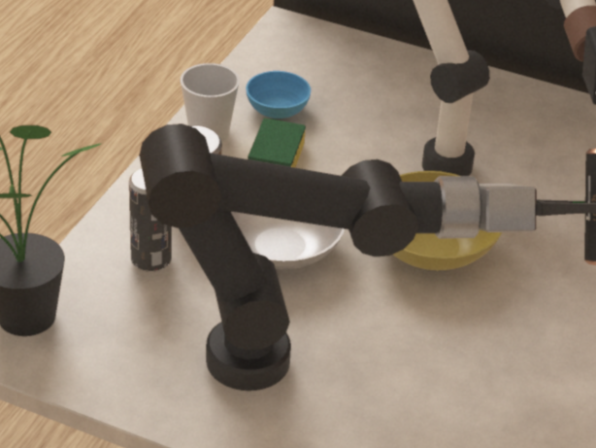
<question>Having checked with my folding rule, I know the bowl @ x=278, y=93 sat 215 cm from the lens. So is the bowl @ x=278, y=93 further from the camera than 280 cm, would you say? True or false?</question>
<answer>False</answer>
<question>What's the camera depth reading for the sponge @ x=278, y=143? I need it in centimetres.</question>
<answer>202 cm</answer>
